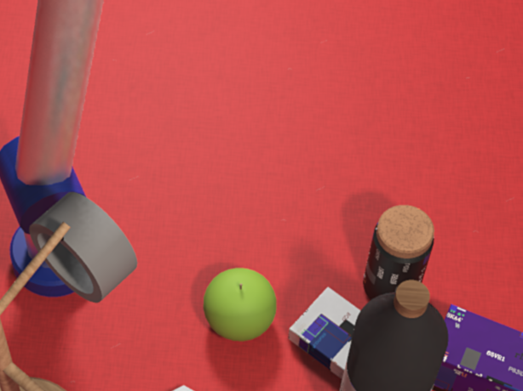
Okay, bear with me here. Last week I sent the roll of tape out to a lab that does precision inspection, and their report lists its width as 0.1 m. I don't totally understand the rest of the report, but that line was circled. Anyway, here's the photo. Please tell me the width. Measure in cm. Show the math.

Real span = 10.0 cm (from the question)
Answer: 10.0 cm
